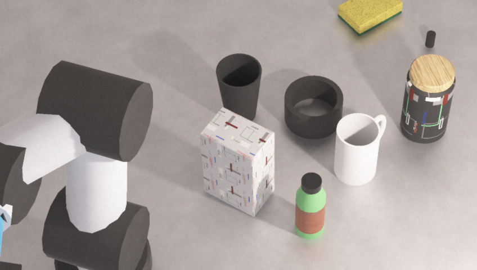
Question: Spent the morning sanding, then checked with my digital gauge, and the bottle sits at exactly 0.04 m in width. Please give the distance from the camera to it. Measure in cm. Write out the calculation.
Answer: Actual span ≈ 4.0 cm (given)
Endpoints: (295, 205), (325, 206)
Apparent span = sqrt((325 - 295)^2 + (206 - 205)^2) = 30 px
Focal length ≈ 1090 px
Depth = focal length * actual span / apparent span = 1090 * 4.0 / 30 = 145.3 cm
